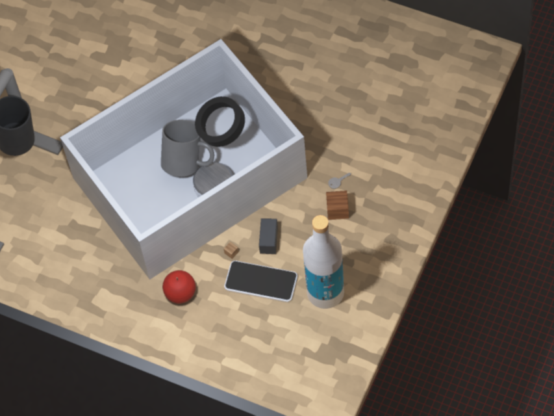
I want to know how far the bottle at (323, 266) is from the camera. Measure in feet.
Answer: 11.1 ft.
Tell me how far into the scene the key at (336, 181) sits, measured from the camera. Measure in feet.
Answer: 12.1 ft.
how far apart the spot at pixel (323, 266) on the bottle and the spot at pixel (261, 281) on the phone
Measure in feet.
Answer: 0.8 ft.
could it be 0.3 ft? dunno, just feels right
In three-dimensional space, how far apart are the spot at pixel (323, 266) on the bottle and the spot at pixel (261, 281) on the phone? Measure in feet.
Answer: 0.8 ft.
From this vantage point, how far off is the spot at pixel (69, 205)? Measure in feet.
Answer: 12.1 ft.
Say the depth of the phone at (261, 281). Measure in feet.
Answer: 11.7 ft.
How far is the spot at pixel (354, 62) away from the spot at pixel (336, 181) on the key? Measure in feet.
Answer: 1 ft.
